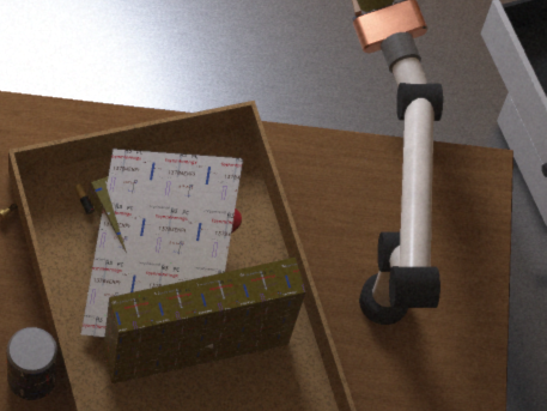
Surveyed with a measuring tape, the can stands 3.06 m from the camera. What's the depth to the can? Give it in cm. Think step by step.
Distance from the camera = 306.0 cm (given)
No estimate is needed, so the answer is 306.0 cm.
